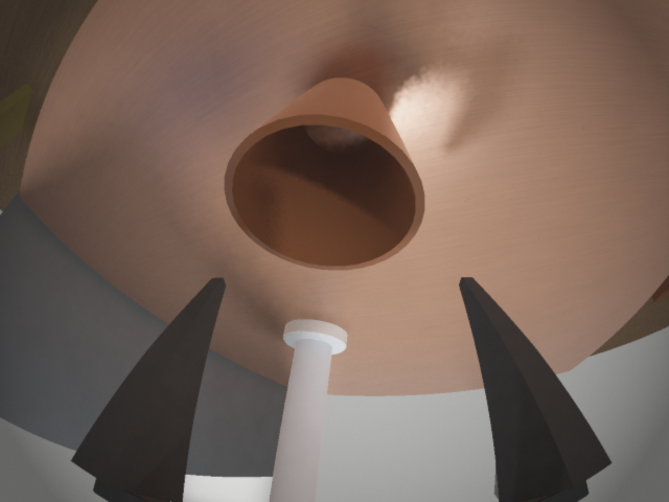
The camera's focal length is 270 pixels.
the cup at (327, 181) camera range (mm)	137
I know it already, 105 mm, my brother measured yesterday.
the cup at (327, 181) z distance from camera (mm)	105
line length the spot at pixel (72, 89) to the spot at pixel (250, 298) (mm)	223
